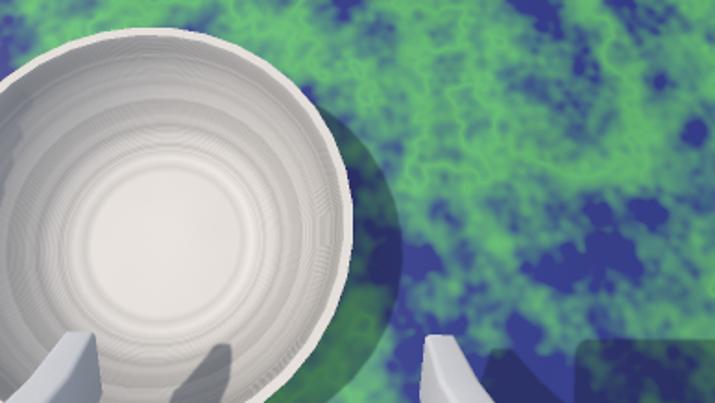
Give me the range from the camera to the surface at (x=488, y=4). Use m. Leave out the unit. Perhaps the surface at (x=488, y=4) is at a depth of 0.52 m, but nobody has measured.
0.273
